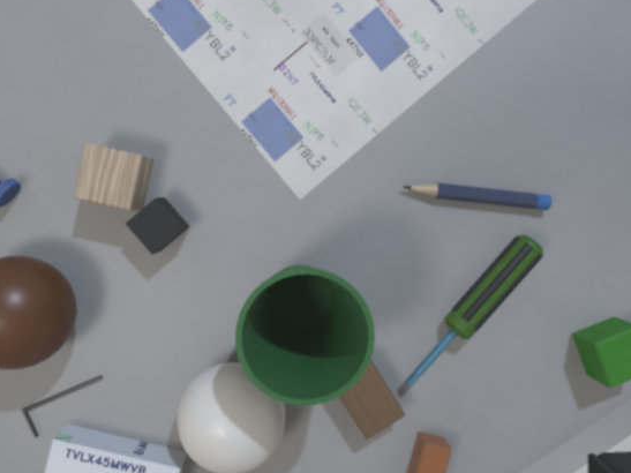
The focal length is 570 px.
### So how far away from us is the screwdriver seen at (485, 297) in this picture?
It's roughly 363 millimetres from the lens.

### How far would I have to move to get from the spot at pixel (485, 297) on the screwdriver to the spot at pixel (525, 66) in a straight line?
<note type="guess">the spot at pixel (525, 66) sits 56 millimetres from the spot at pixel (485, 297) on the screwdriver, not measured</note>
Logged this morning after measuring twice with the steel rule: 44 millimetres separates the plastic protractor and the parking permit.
About 153 millimetres apart.

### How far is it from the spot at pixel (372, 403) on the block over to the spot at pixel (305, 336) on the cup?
Around 60 millimetres, point to point.

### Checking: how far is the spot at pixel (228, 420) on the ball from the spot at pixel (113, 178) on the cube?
Somewhere around 154 millimetres.

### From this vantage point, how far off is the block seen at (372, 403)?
About 363 millimetres from the camera.

